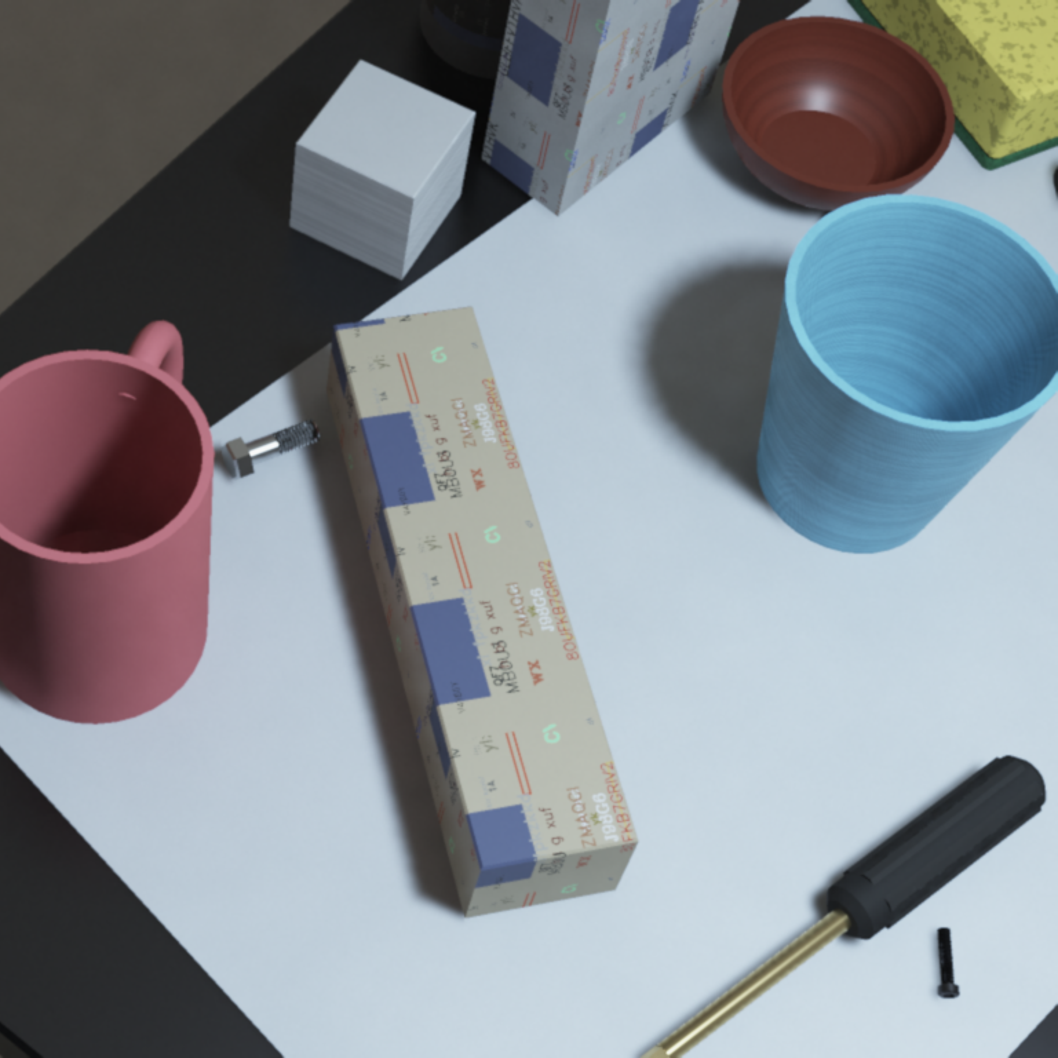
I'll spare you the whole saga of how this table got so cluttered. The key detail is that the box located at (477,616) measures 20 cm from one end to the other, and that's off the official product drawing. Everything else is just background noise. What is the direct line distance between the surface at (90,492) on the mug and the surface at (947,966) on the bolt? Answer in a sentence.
The direct distance between the surface at (90,492) on the mug and the surface at (947,966) on the bolt works out to 30.2 cm.

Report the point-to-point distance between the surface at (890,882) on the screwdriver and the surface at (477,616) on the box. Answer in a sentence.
Going straight from the surface at (890,882) on the screwdriver to the surface at (477,616) on the box covers 14.7 cm.

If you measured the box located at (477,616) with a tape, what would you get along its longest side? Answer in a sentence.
The longest visible dimension of the box located at (477,616) is 20 cm.

